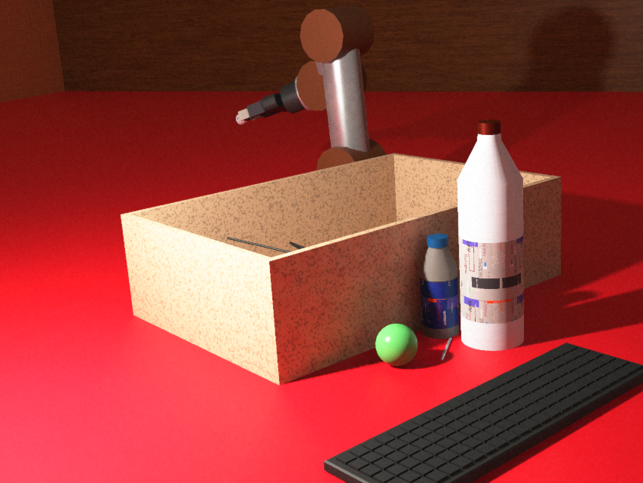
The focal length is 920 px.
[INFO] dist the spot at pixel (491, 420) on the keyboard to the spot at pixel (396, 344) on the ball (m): 0.208
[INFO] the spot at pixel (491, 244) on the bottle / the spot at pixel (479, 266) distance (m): 0.034
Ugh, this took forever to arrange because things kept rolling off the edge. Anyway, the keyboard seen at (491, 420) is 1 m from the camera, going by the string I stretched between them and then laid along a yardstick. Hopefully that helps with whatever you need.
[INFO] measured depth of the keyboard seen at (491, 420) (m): 1
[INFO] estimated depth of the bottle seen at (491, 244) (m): 1.186
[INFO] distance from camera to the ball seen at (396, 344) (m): 1.169
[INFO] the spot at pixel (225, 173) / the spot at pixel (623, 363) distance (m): 1.578
